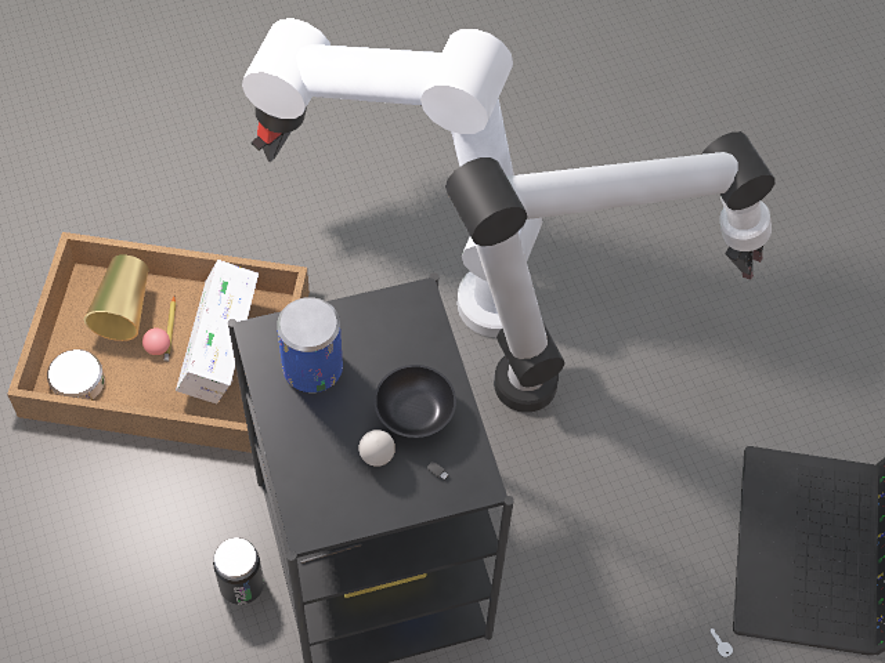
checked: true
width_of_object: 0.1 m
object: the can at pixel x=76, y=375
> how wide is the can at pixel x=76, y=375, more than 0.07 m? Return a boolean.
True
